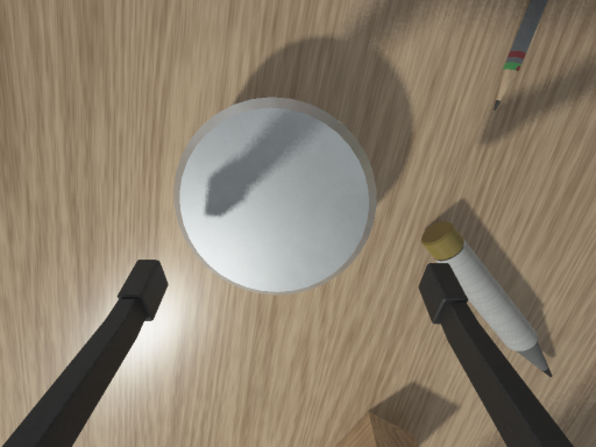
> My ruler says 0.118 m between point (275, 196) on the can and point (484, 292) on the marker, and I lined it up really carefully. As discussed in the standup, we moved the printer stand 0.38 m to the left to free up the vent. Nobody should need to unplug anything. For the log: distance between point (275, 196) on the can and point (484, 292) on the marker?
0.118 m.
